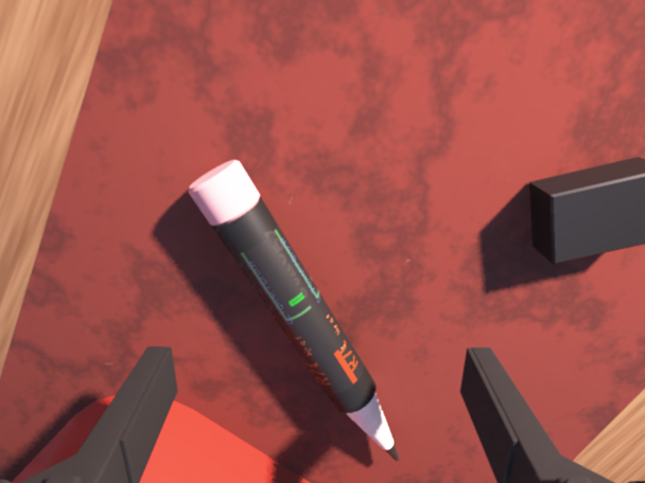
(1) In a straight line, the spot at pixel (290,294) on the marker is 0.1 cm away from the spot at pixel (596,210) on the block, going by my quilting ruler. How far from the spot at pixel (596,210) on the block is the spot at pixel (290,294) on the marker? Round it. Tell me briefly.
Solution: It looks closer to 0.1 meters, so I'd double-check that 0.1 cm.
